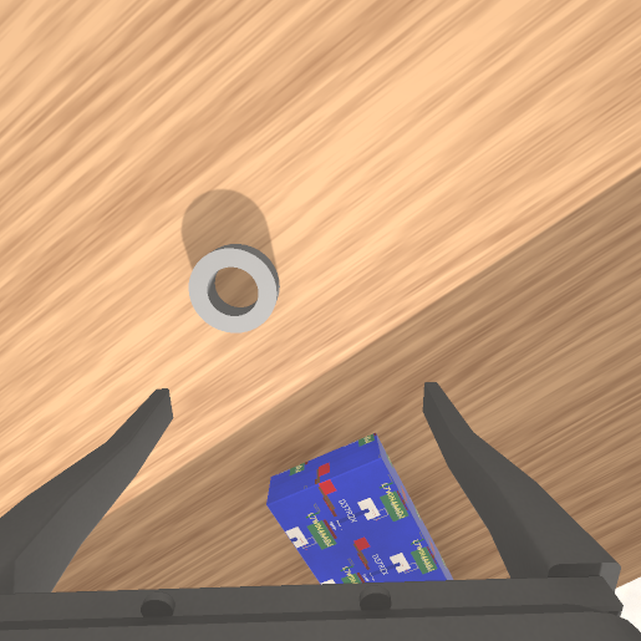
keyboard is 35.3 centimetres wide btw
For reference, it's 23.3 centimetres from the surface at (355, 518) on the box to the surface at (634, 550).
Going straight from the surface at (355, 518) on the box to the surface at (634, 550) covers 23.3 centimetres.
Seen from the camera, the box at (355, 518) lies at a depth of 26 centimetres.
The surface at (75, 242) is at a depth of 22.8 centimetres.
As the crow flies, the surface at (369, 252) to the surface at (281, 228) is 5.2 centimetres.
